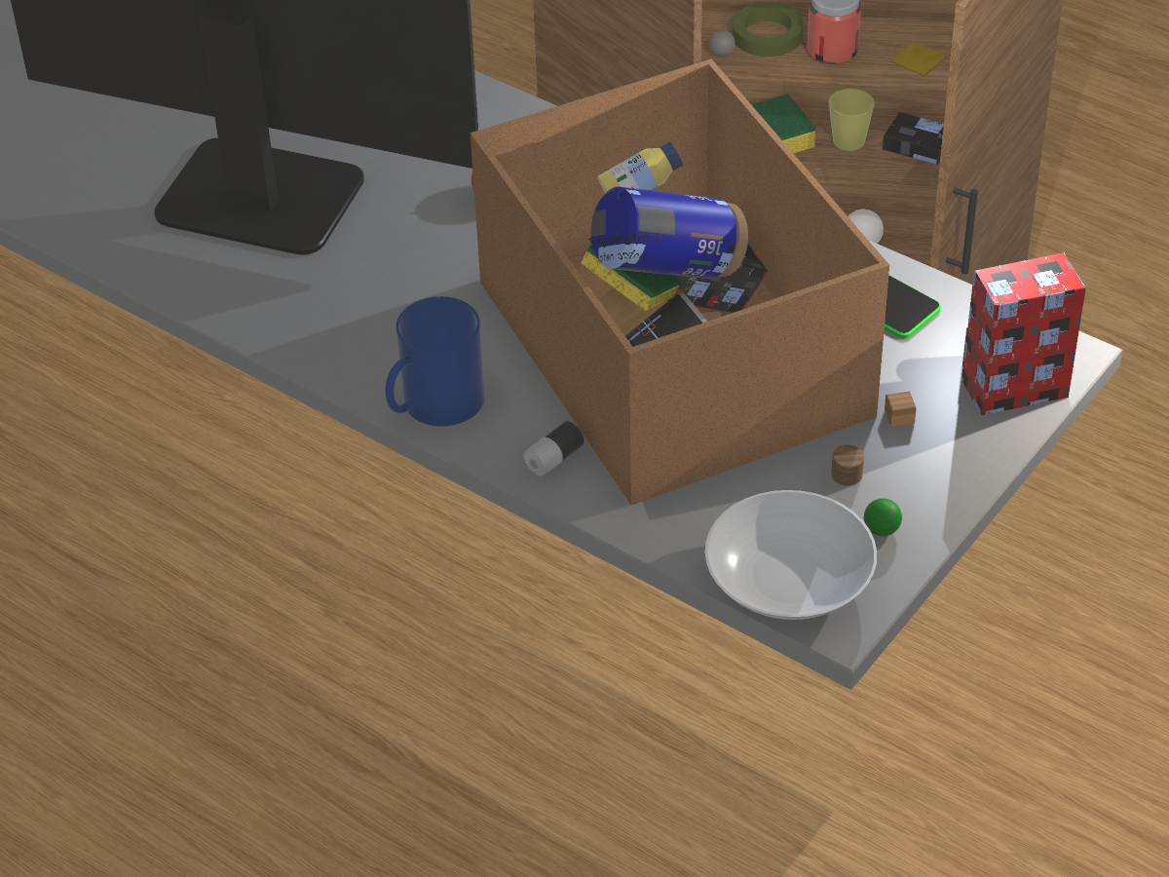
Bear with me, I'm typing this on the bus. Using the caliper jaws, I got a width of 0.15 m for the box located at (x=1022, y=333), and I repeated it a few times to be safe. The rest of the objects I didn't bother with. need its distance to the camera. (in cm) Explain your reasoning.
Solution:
Real span = 15.0 cm (from the question)
Endpoints: (967, 328), (1076, 341)
Span in pixels = sqrt((1076 - 967)^2 + (341 - 328)^2) = 110 px
Focal length ≈ 2500 px
Depth = focal length * real span / span in pixels = 2500 * 15.0 / 110 = 340.9 cm
